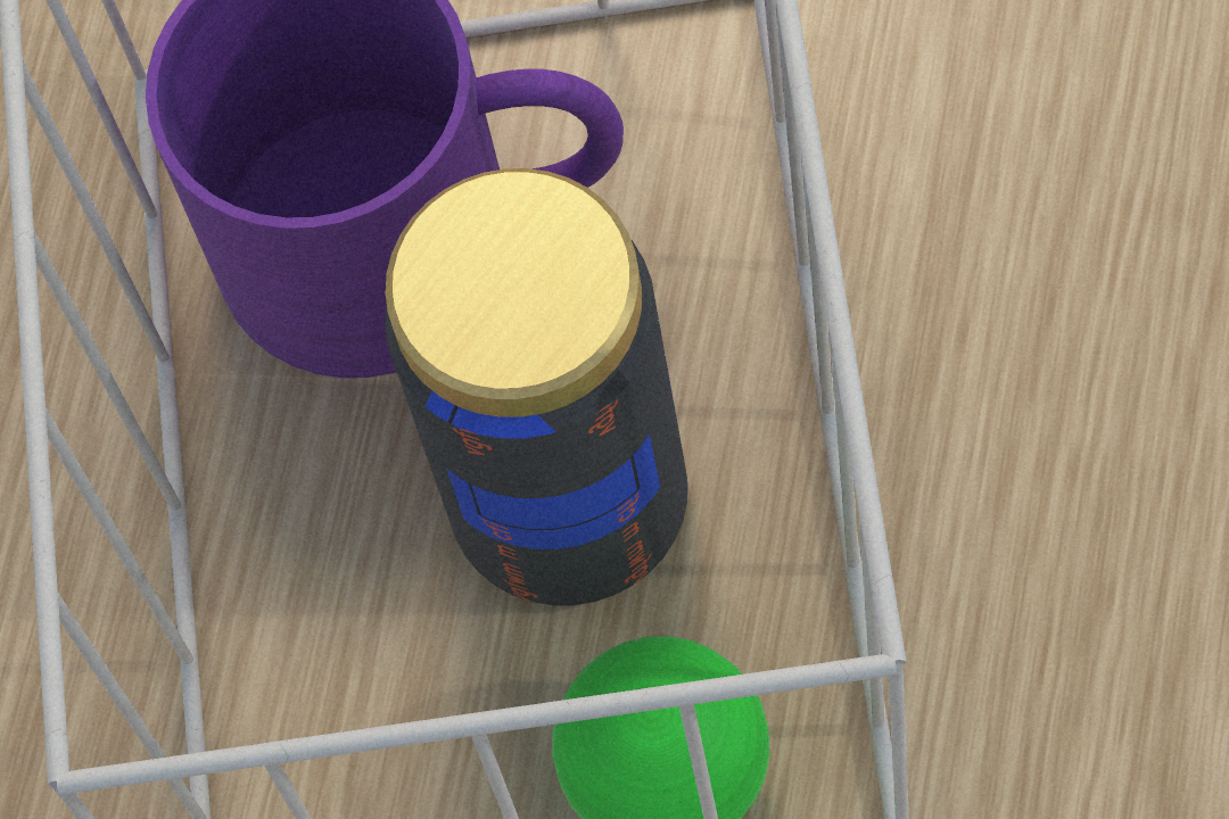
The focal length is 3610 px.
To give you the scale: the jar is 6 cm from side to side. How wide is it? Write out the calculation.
Real size = 6.0 cm (your figure)
So the width is 6.0 cm.
